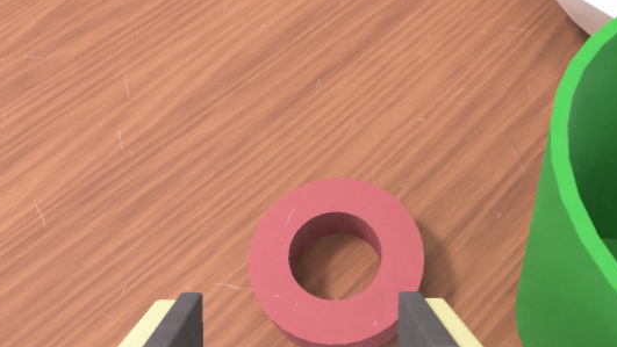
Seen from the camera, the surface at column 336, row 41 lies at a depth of 0.254 m.
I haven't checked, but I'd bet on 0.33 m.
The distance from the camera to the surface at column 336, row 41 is 0.254 m.
